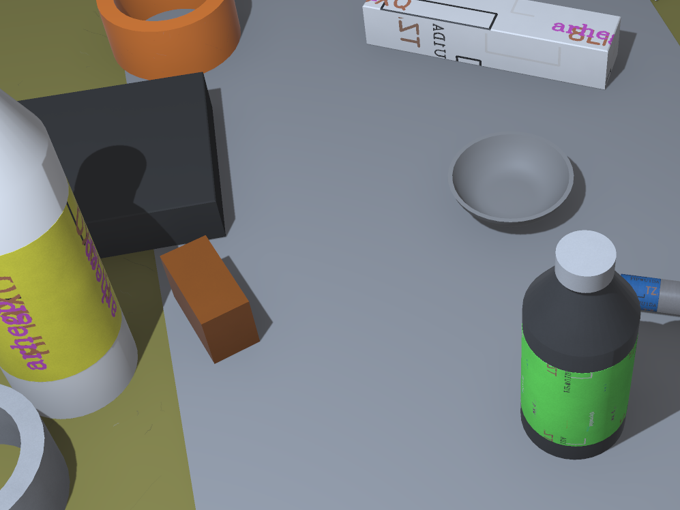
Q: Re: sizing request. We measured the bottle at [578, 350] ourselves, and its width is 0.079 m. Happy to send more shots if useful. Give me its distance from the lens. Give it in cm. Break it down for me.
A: True size ≈ 7.9 cm (as stated)
Edge pixels: (522, 342), (636, 347)
Apparent size = √((636 − 522)² + (347 − 342)²) = 114 px
Focal length ≈ 1160 px
Distance from the camera = focal length × true size / apparent size = 1160 × 7.9 / 114 = 80.4 cm
